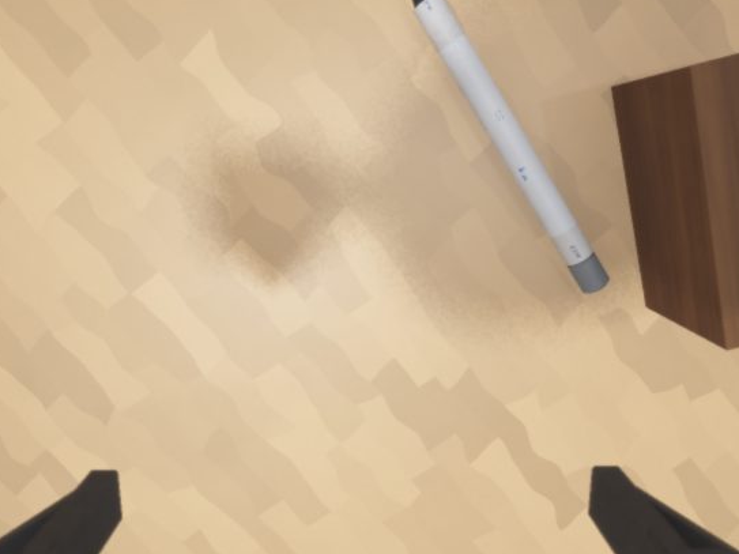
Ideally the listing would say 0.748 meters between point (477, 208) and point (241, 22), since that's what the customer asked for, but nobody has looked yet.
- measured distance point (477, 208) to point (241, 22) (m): 0.107
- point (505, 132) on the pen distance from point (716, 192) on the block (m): 0.07
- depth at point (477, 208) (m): 0.236
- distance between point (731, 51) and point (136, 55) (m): 0.211
